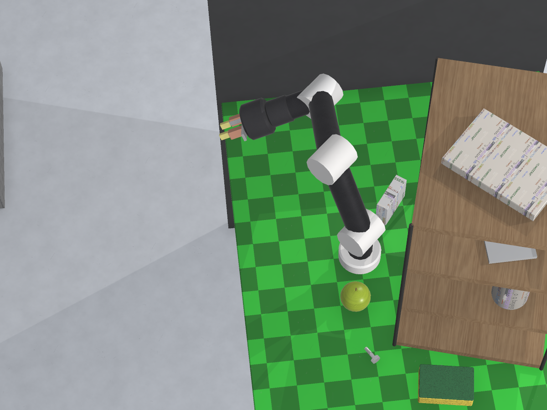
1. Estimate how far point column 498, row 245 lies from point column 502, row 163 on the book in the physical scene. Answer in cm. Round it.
20 cm
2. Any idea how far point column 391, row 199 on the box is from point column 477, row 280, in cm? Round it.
46 cm
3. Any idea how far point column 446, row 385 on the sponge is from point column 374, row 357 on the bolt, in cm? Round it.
16 cm
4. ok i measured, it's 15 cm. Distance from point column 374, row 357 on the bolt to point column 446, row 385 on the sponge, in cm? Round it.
15 cm
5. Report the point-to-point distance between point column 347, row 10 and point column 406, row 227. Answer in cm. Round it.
46 cm
